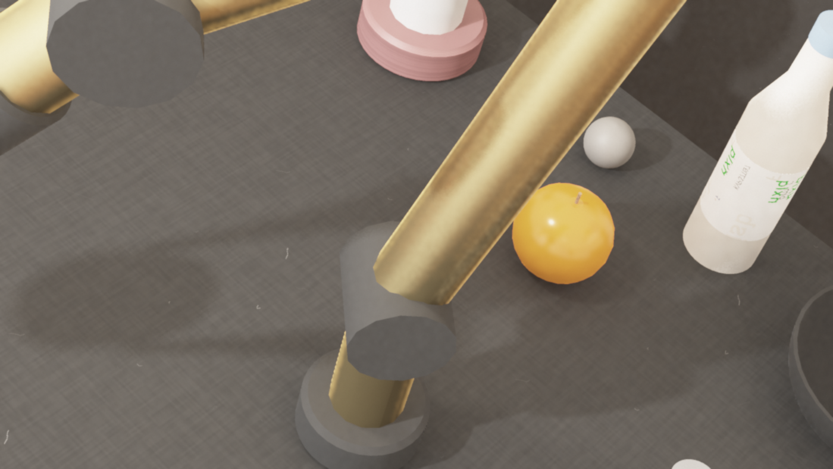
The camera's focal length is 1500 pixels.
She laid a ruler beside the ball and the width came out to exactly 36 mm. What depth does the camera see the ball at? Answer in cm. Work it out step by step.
Actual size ≈ 3.6 cm (your figure)
Opposite edges: (583, 142), (635, 142)
Apparent size = 635 - 583 = 52 px
Distance = focal length * actual size / apparent size = 1500 * 3.6 / 52 = 103.8 cm
